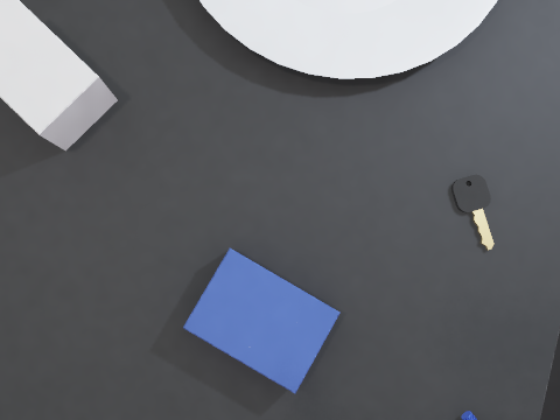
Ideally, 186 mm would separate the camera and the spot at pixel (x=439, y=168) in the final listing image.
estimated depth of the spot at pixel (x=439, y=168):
376 mm.
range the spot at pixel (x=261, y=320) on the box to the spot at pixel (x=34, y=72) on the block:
209 mm.
